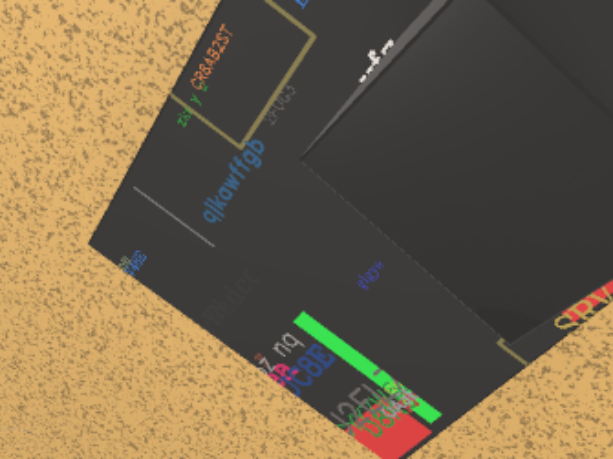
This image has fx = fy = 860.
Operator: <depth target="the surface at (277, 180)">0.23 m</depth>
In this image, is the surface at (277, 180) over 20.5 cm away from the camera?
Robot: yes
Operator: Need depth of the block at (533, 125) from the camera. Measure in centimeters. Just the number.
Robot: 12.6
